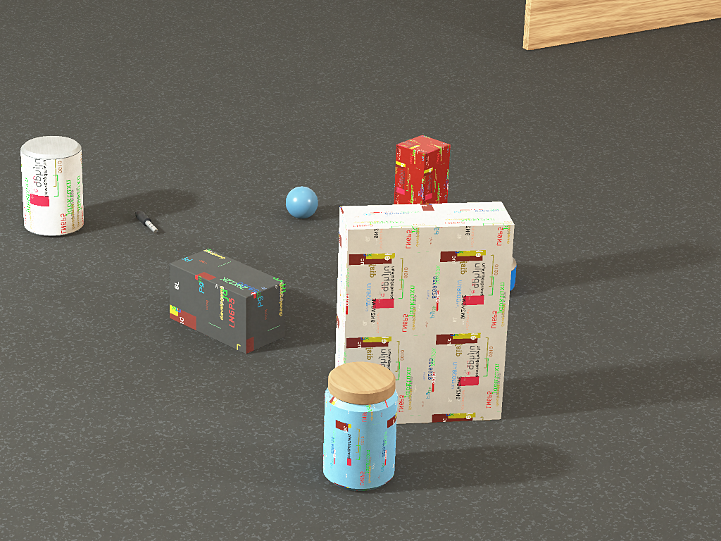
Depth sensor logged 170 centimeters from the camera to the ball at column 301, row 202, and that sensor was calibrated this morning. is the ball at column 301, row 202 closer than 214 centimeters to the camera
Yes.
